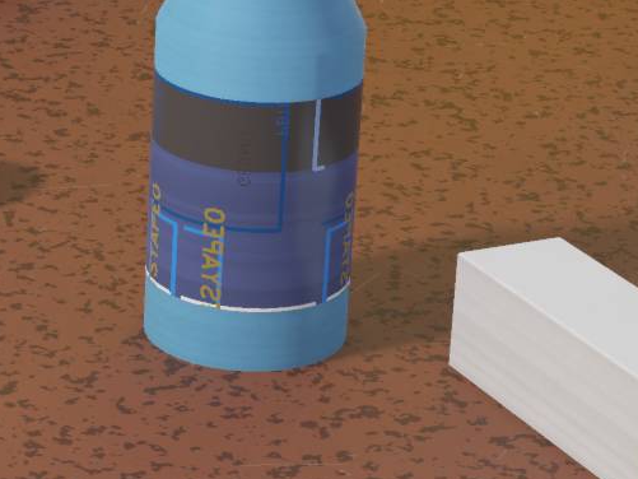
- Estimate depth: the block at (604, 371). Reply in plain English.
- The distance between the lens and the block at (604, 371) is 0.638 meters.
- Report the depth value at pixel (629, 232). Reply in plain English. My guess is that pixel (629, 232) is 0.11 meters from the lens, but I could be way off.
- Relative to the camera, pixel (629, 232) sits at a depth of 0.783 meters.
